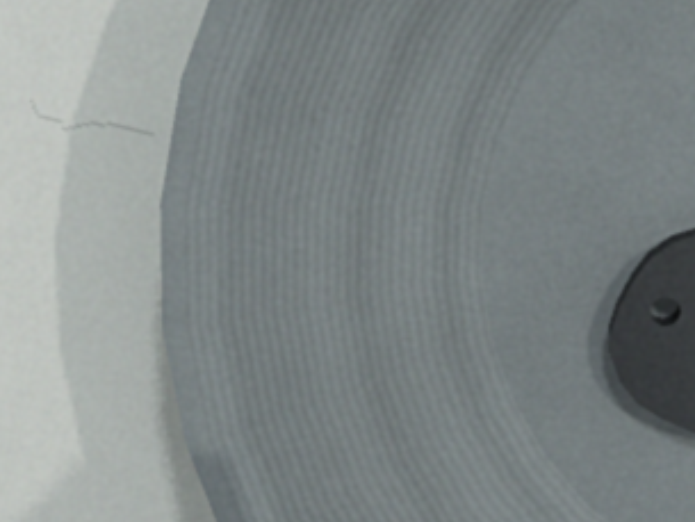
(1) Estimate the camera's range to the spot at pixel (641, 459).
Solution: About 0.213 m
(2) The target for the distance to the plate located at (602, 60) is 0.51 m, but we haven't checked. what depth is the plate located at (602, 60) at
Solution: About 0.195 m
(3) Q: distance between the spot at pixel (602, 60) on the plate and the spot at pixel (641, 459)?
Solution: About 0.057 m
